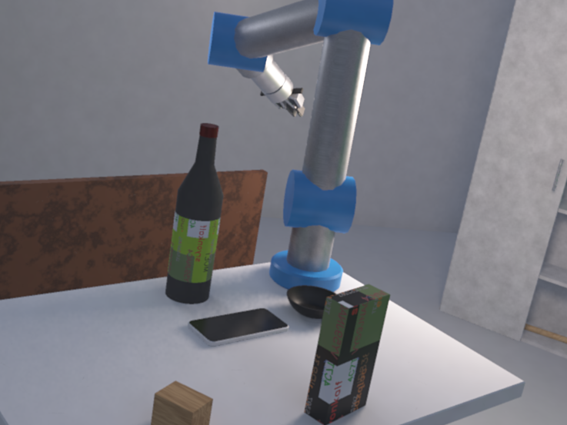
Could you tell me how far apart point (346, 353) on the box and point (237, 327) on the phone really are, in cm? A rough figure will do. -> roughly 28 cm
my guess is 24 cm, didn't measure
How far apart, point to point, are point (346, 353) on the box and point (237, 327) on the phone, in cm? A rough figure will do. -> roughly 28 cm
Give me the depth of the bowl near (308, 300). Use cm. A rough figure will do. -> roughly 136 cm
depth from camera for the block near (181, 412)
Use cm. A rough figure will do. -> roughly 92 cm
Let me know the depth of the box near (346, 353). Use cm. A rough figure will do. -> roughly 99 cm
